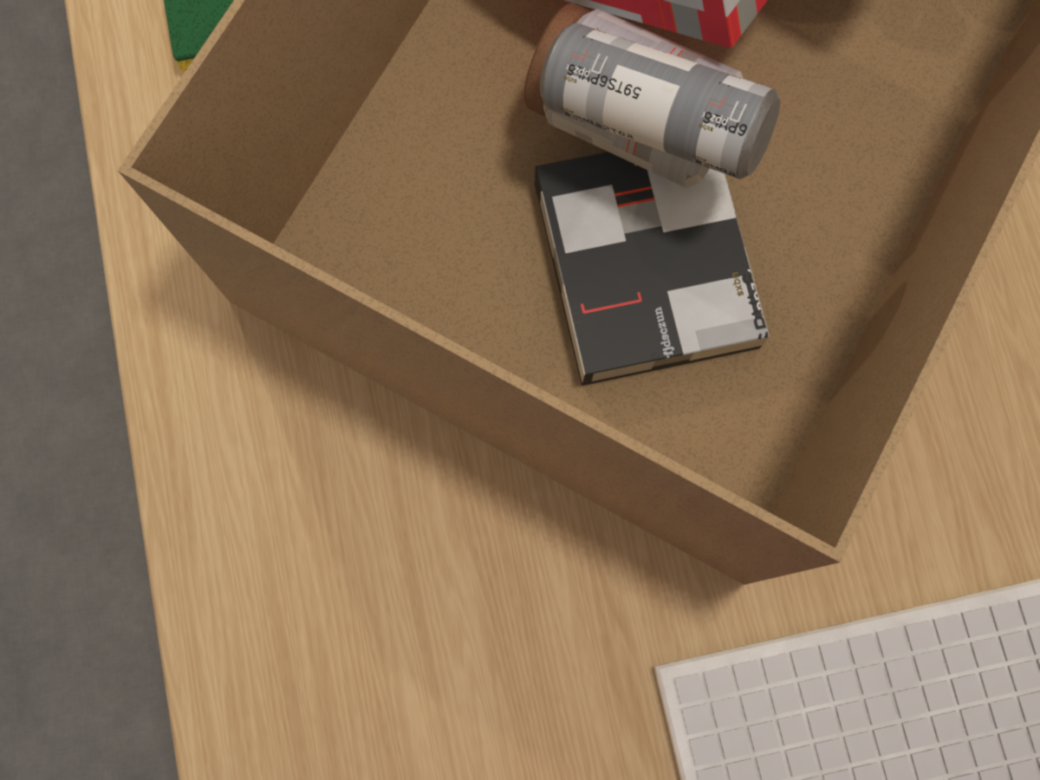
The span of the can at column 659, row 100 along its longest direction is 138mm.
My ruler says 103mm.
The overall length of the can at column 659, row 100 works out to 103mm.
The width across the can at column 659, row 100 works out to 39mm.
